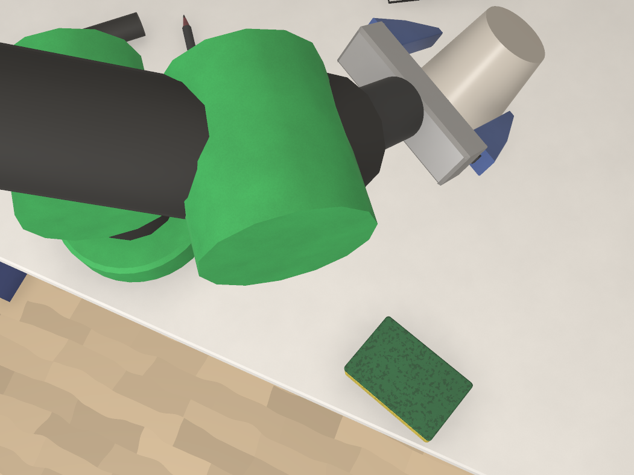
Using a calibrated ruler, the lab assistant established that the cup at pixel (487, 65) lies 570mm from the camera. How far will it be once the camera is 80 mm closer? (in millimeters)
That comes to 490 mm.
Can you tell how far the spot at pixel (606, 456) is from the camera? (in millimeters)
568 mm.
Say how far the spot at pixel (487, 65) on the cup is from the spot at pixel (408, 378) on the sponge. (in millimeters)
268 mm
